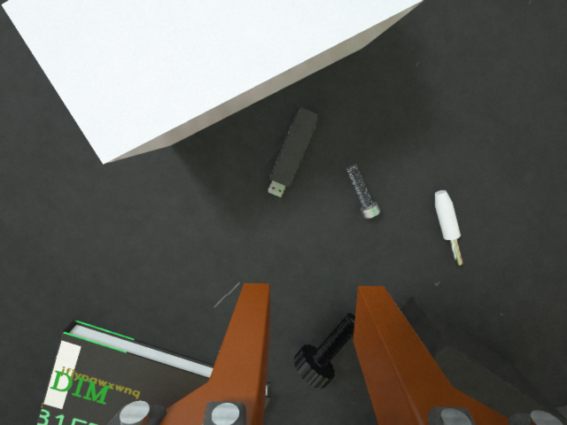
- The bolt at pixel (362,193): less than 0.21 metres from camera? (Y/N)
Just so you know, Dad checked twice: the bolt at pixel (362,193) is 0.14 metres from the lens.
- Y.
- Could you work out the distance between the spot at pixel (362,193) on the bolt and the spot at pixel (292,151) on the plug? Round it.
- Around 0.03 metres.
